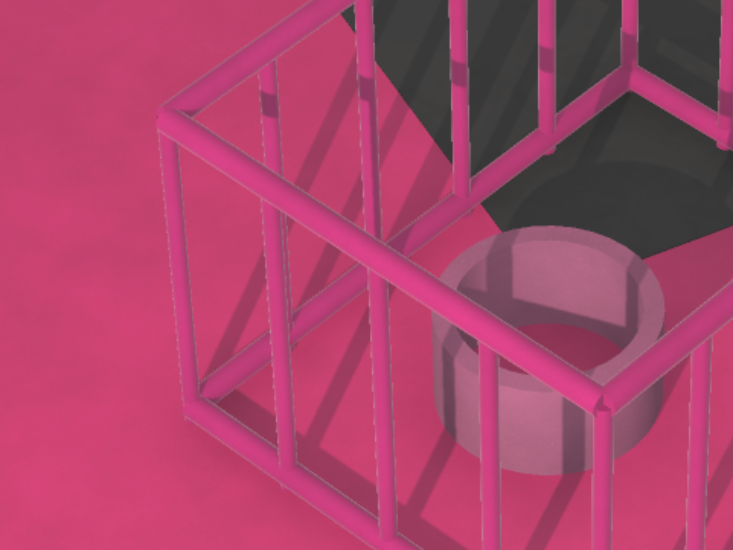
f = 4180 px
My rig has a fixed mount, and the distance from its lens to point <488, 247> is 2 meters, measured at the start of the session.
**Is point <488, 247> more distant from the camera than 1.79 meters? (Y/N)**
Y

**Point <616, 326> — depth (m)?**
That's 2.02 meters.

